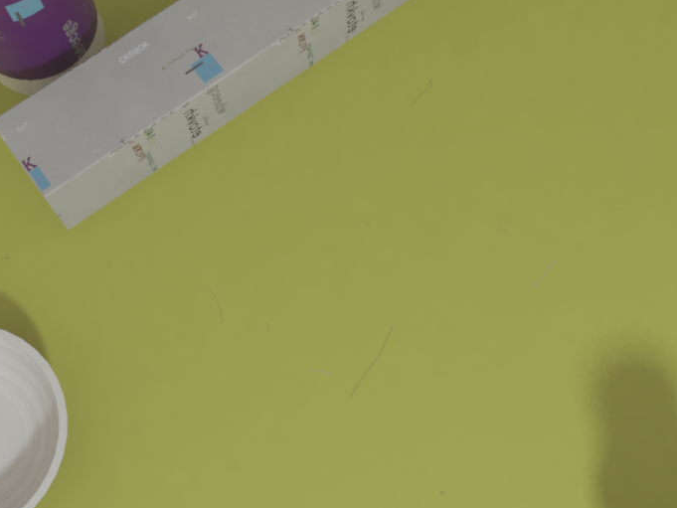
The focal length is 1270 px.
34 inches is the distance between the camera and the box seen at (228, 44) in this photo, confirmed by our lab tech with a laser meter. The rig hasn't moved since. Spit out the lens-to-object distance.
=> 34 inches
